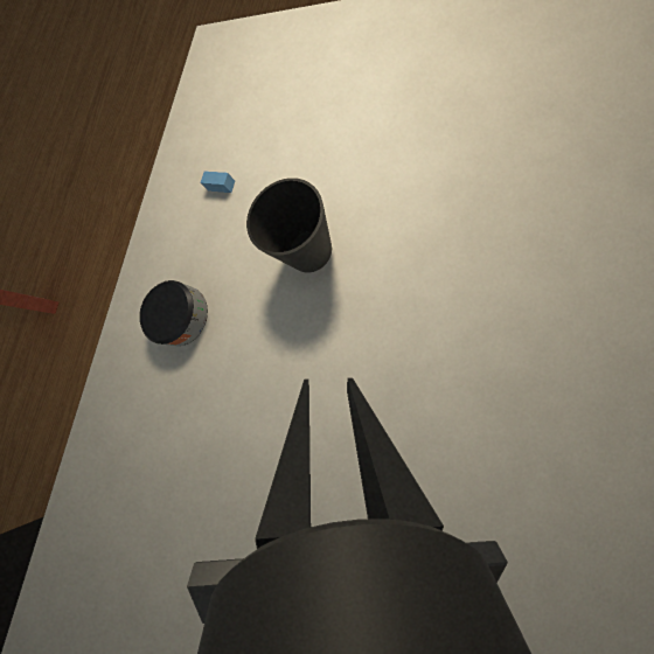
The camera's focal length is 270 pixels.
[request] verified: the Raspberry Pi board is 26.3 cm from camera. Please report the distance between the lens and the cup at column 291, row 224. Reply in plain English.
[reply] Measured from the camera, the cup at column 291, row 224 is 33.2 cm away.
